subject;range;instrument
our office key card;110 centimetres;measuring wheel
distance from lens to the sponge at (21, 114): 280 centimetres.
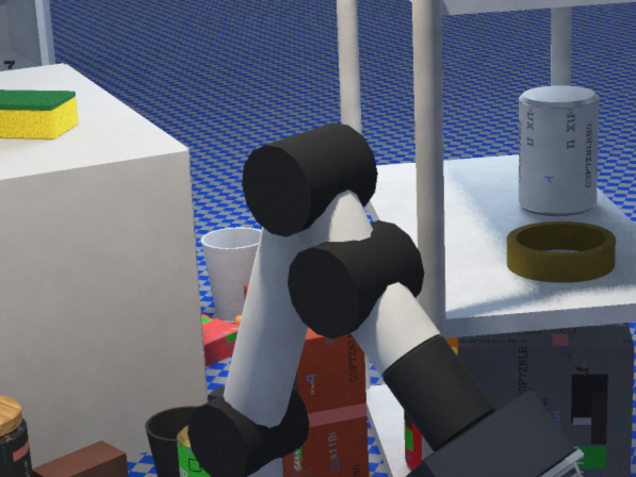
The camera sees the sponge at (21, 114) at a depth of 280 centimetres.
